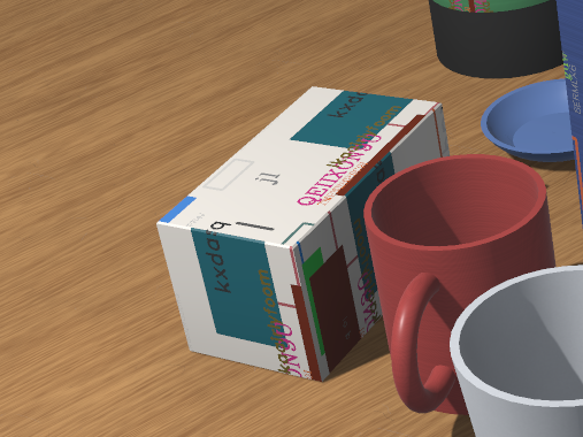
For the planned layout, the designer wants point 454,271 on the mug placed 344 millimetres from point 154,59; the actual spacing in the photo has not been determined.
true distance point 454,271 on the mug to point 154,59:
430 millimetres.
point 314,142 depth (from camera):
770 millimetres.
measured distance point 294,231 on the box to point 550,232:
104 millimetres.
